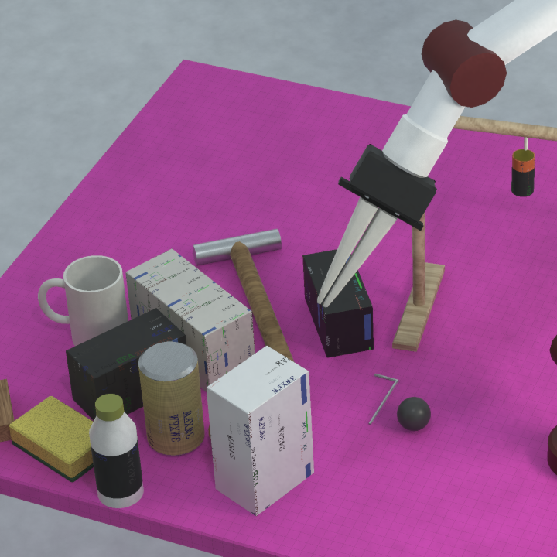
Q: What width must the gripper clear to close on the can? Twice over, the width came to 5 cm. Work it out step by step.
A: True span = 5.0 cm (your figure)
No estimate is needed, so the answer is 5.0 cm.
